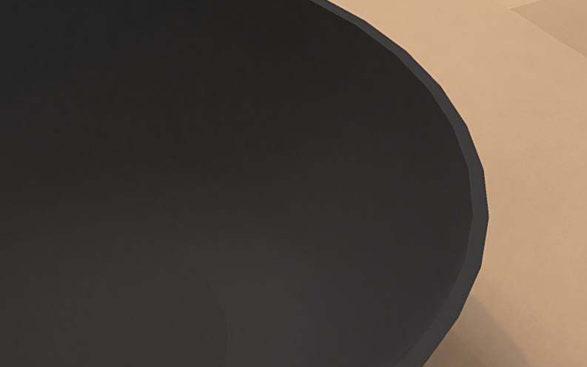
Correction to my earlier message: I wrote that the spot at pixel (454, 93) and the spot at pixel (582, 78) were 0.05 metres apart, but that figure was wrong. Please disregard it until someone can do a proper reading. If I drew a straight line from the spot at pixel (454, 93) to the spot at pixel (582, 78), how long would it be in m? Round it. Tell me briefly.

Roughly 0.04 metres.

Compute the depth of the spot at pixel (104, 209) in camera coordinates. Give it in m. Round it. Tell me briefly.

The camera is 0.31 metres from the spot at pixel (104, 209).

